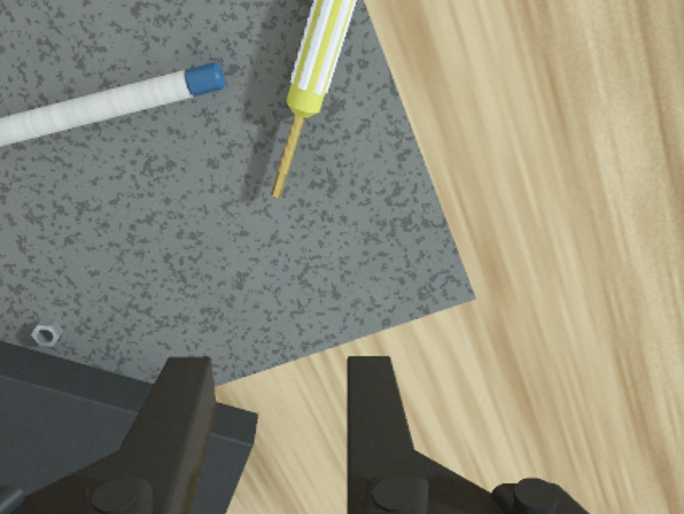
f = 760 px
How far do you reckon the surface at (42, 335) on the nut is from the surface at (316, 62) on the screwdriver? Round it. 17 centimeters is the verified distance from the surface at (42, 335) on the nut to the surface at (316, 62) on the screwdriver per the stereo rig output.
Straight line: 17 centimeters.
